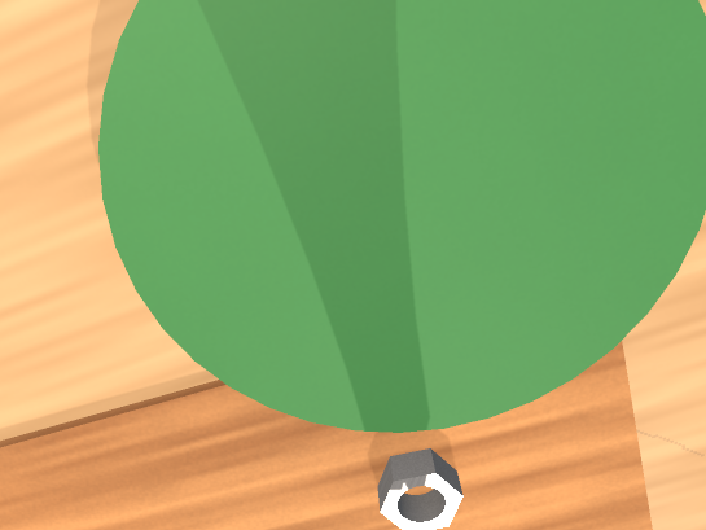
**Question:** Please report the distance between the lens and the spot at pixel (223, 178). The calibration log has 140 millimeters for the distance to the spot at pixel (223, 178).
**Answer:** 140 millimeters.

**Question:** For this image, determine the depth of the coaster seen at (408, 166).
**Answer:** Around 141 millimeters.

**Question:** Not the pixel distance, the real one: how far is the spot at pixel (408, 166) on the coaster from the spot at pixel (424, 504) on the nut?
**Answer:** Around 87 millimeters.

